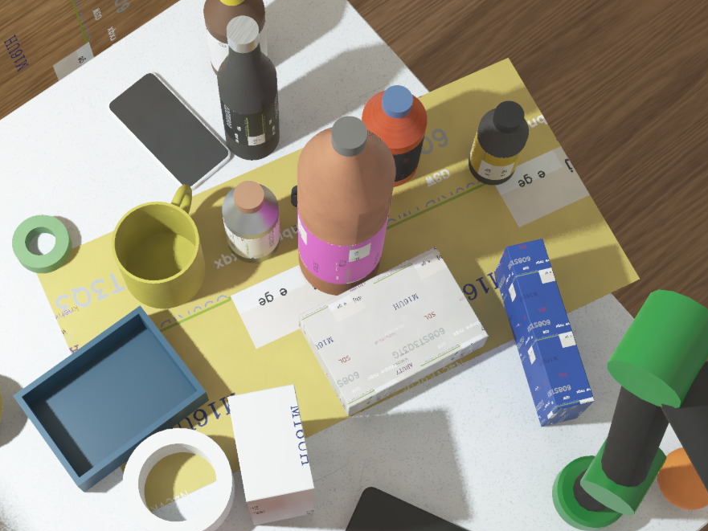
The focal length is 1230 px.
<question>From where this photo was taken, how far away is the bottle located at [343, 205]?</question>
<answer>Relative to the camera, the bottle located at [343, 205] sits at a depth of 1074 mm.</answer>
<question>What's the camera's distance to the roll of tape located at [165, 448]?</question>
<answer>The distance from the camera to the roll of tape located at [165, 448] is 1215 mm.</answer>
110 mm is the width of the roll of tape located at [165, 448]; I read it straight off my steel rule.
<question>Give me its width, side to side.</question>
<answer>The width of the roll of tape located at [165, 448] is 110 mm.</answer>
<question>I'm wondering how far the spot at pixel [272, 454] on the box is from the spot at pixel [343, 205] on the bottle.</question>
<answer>The segment joining the spot at pixel [343, 205] on the bottle and the spot at pixel [272, 454] on the box has a length of 226 mm.</answer>
